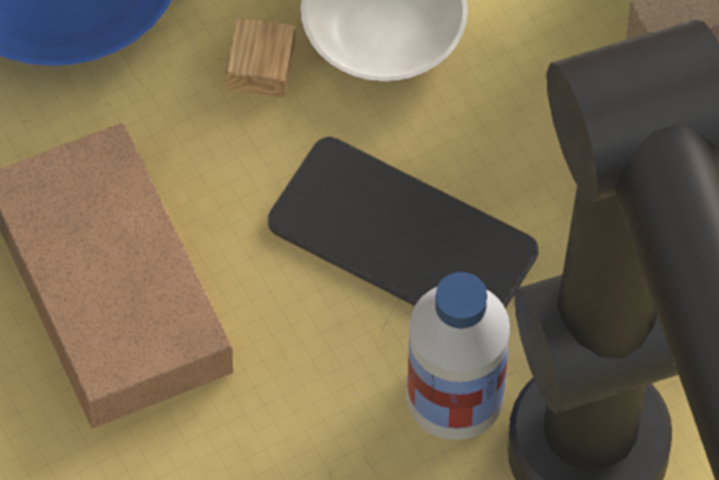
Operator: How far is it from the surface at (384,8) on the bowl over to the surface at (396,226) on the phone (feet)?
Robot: 0.5 ft.
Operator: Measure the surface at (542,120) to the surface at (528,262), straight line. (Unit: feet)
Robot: 0.3 ft.
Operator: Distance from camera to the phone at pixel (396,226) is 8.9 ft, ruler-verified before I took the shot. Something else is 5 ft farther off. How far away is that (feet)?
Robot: 13.9 ft.
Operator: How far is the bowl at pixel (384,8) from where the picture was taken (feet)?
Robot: 9.2 ft.
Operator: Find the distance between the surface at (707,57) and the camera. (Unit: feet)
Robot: 7.3 ft.
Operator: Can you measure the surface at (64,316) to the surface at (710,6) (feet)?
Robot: 1.4 ft.
